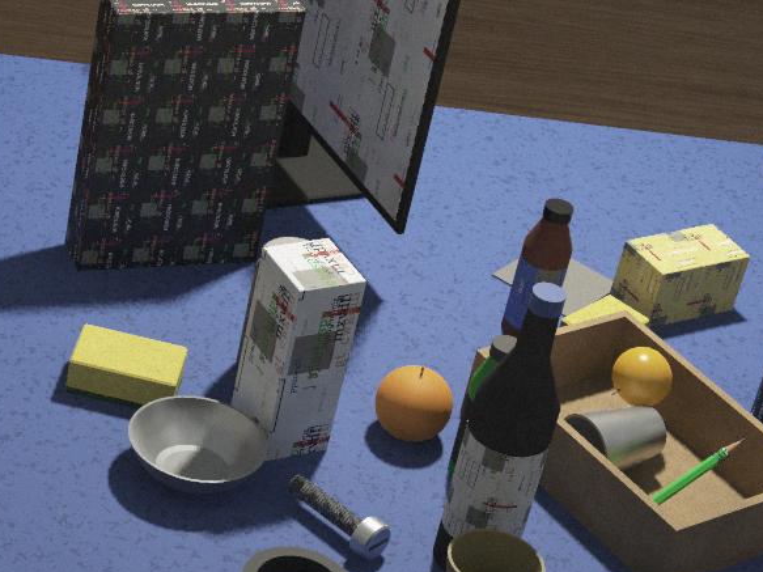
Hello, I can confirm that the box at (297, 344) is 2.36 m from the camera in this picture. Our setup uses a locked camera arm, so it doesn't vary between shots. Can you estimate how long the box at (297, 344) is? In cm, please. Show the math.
Depth = 236.0 cm (from the question)
Endpoints: (274, 459), (319, 240)
Apparent span = √((319 - 274)² + (459 - 240)²) = 224 px
Focal length ≈ 2490 px
Real span = depth × apparent span / focal length = 236.0 × 224 / 2490 = 21.2 cm
